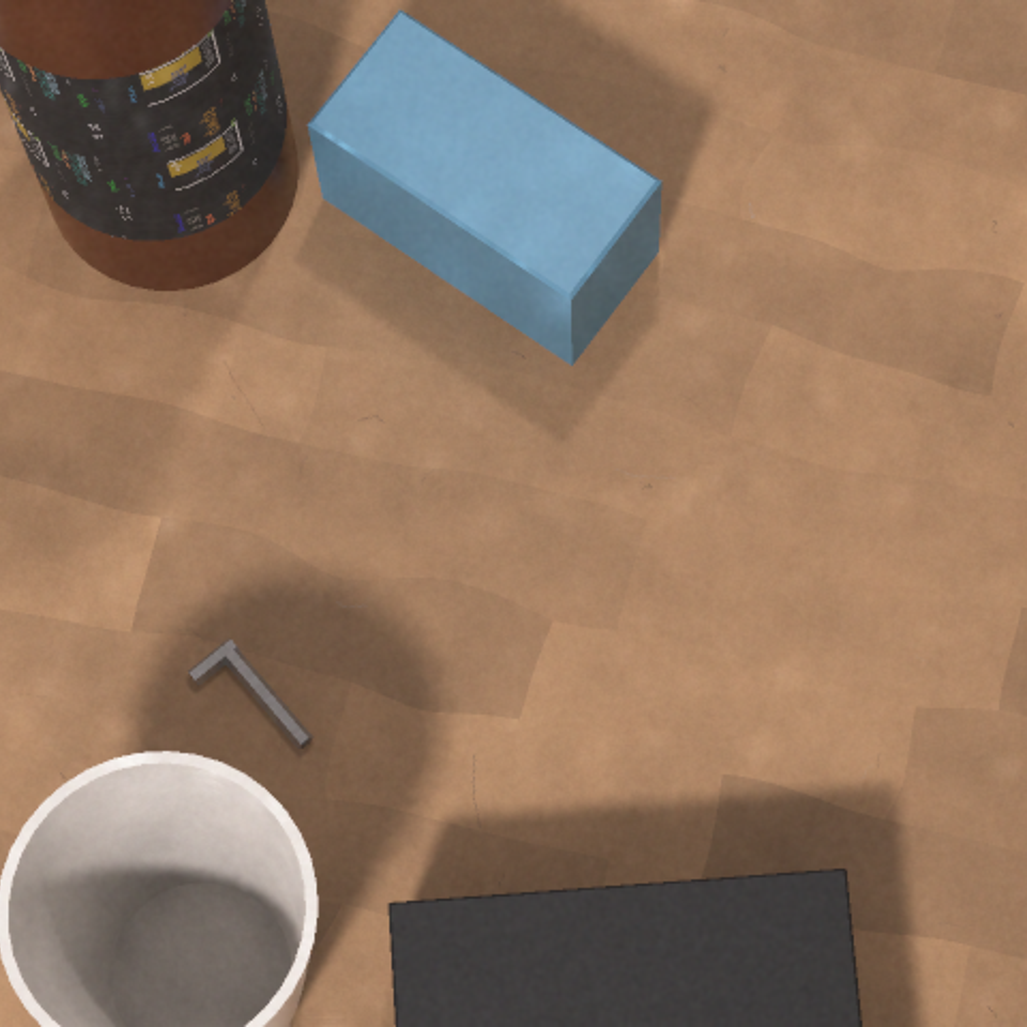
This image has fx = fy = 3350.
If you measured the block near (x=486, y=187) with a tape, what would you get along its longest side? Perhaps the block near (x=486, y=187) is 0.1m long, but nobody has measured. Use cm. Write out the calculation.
Depth ~ 96.2 cm
Endpoints: (338, 86), (631, 283)
Size in pixels = sqrt((631 - 338)**2 + (283 - 86)**2) = 353 px
Real size = depth * size in pixels / focal length = 96.2 * 353 / 3350 = 10.1 cm
